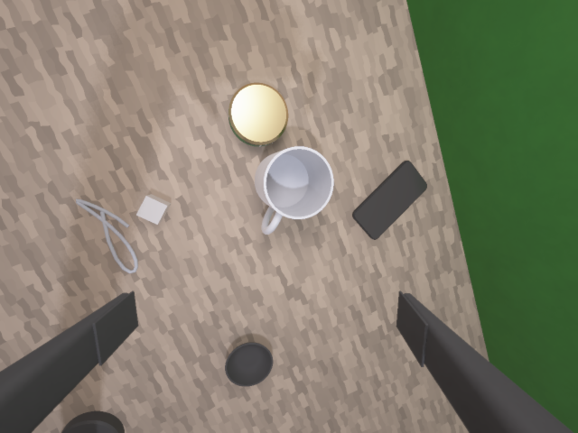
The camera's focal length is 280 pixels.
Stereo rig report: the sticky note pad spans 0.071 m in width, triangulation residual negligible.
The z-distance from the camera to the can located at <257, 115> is 0.395 m.
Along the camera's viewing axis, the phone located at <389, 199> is 0.492 m out.
